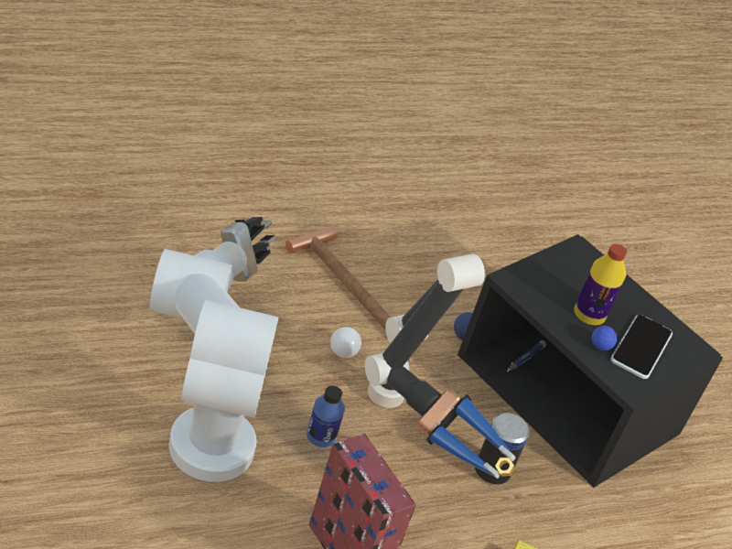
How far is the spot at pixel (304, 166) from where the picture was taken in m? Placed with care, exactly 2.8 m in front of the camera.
2.8 m
